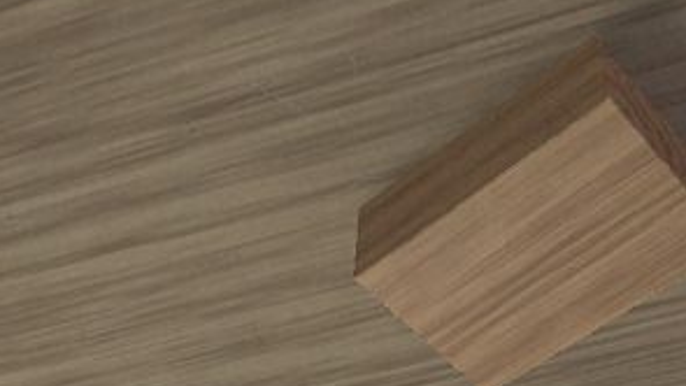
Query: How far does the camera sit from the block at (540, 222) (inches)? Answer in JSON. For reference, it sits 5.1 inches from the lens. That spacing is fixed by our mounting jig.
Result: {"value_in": 5.1}
